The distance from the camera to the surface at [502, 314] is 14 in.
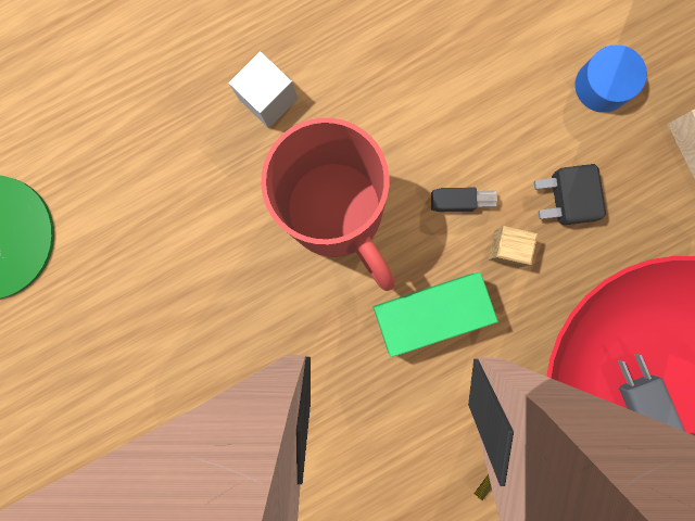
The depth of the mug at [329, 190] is 14.2 in.
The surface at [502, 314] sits 14 in from the camera.
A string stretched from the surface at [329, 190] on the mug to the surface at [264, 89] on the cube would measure 3.3 in.
